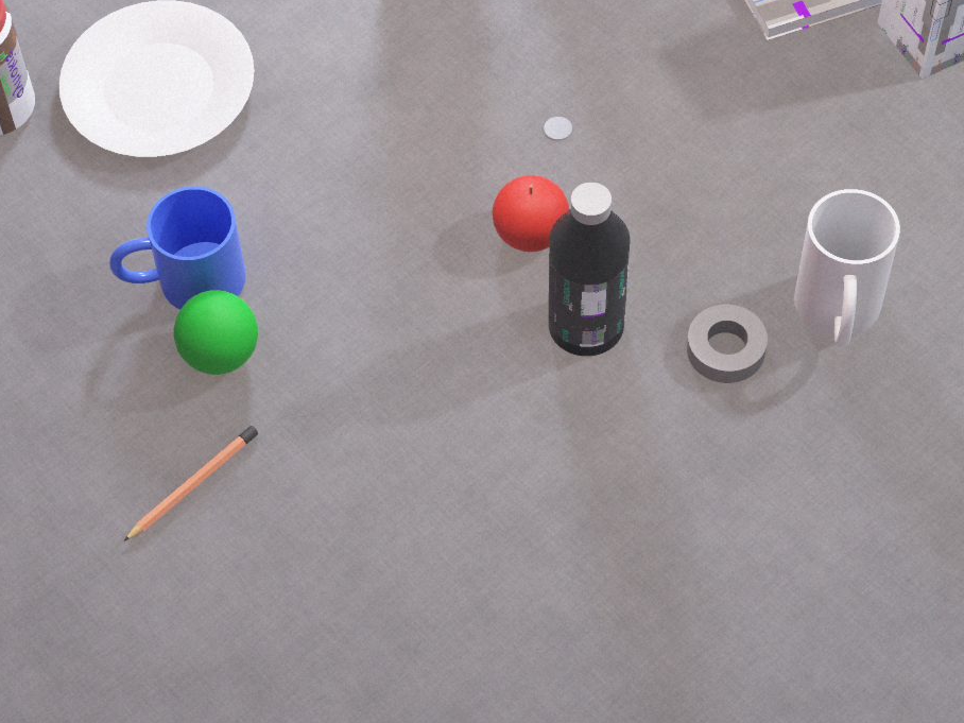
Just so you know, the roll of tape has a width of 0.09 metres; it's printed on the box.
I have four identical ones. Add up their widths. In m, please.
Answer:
0.36 metres
